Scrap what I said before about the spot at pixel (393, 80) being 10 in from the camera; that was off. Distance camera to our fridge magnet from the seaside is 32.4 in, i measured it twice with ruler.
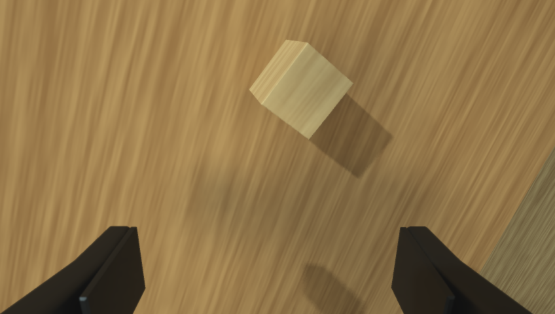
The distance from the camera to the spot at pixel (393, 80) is 7.6 in.
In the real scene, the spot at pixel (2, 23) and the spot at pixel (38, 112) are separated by 1.6 in, point to point.
